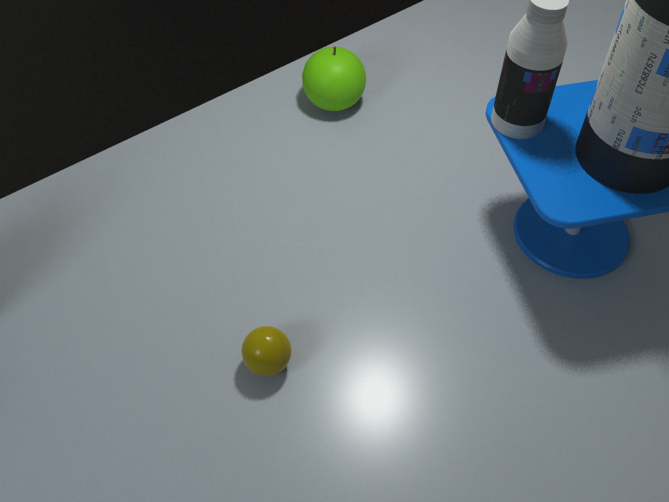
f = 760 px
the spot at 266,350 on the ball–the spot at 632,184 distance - 33 cm
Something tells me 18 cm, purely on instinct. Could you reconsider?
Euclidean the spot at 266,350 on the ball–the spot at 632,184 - 33 cm
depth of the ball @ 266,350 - 63.3 cm
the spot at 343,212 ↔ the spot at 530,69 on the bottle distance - 24.9 cm
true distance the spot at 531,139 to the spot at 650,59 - 14.5 cm
